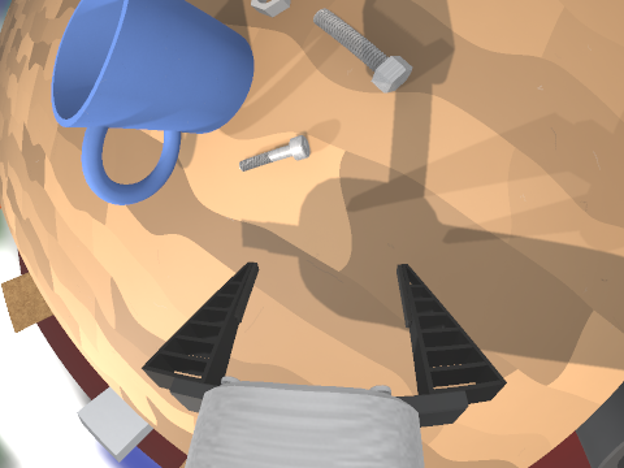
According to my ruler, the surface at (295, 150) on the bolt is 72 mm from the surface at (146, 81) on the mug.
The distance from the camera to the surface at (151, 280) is 201 mm.
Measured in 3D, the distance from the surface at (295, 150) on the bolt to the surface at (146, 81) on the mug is 72 mm.
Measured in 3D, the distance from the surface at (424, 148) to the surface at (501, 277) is 73 mm.
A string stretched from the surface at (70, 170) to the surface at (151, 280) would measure 164 mm.
